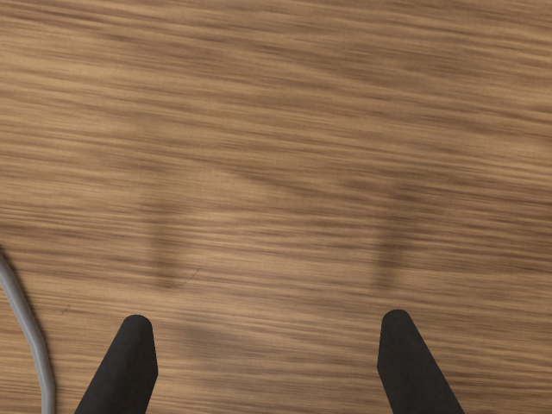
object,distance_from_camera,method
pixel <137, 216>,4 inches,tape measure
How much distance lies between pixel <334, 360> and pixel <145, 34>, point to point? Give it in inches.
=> ~4 inches
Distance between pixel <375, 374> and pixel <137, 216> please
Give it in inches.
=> ~3.4 inches
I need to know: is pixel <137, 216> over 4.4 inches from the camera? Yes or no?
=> No
